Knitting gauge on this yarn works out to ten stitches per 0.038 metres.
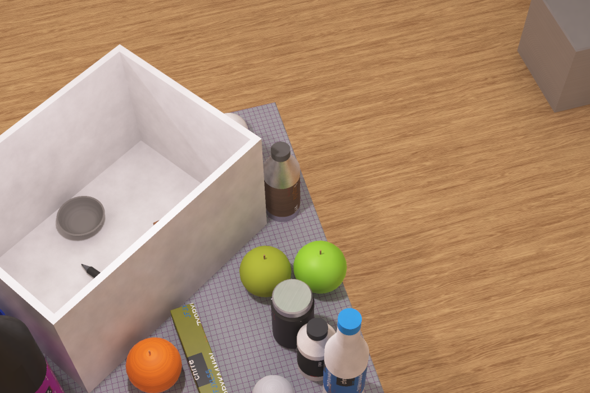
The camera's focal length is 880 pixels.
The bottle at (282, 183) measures 0.06 metres across.
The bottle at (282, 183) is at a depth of 1.38 metres.
